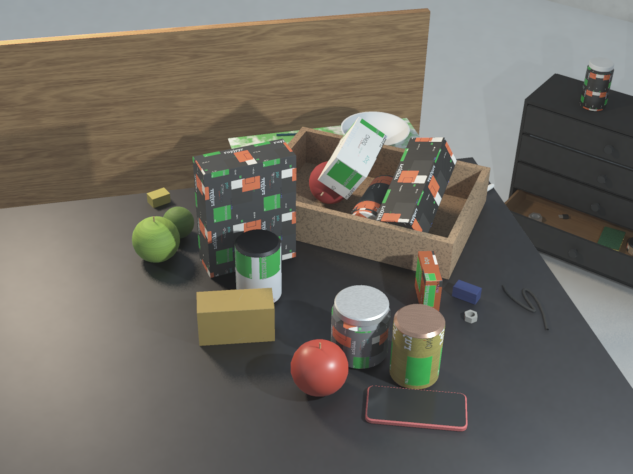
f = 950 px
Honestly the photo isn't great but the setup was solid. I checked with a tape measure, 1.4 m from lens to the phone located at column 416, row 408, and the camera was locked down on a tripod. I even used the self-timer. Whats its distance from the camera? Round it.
1.4 m.
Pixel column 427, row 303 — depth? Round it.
Depth: 1.6 m.
